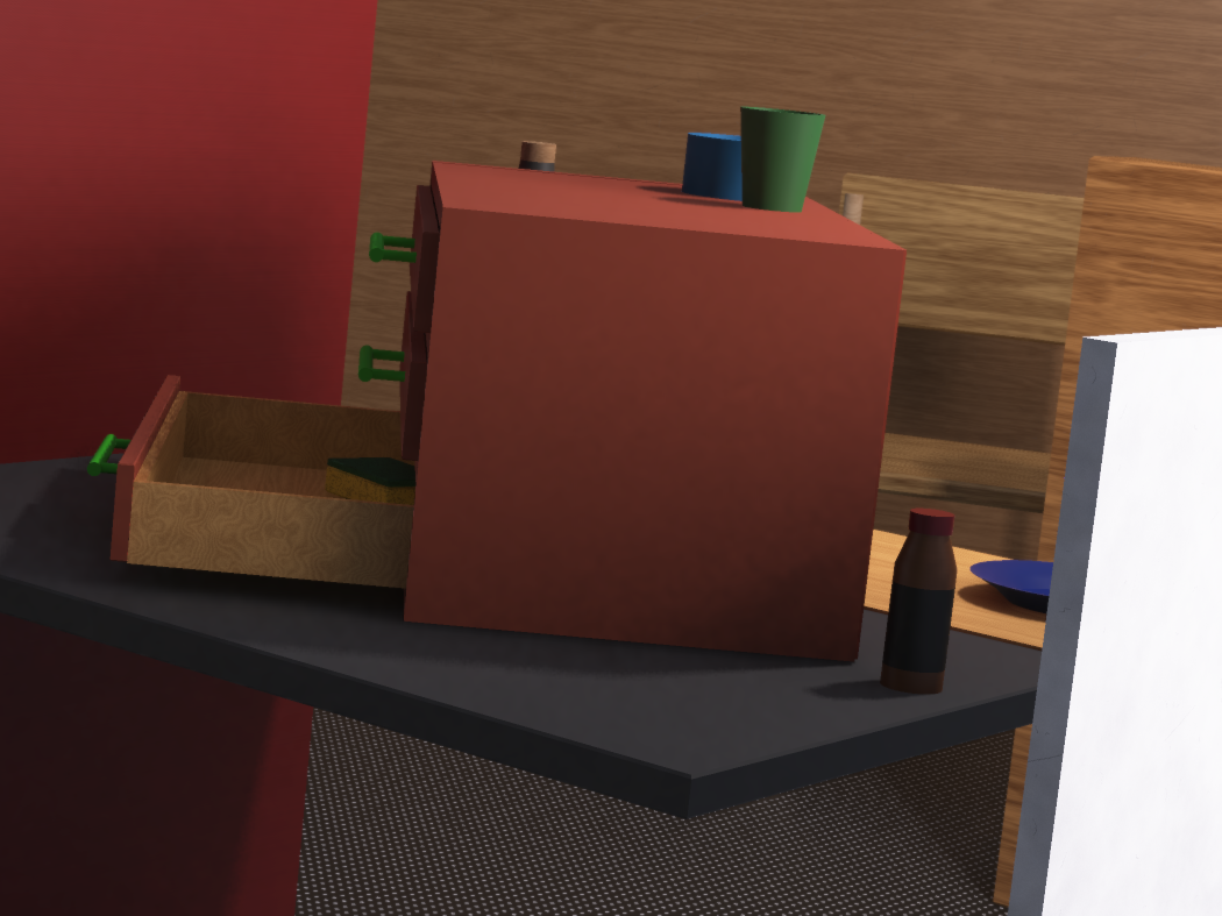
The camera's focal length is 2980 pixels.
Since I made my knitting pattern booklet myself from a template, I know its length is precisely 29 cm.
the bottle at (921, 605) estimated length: 13 cm
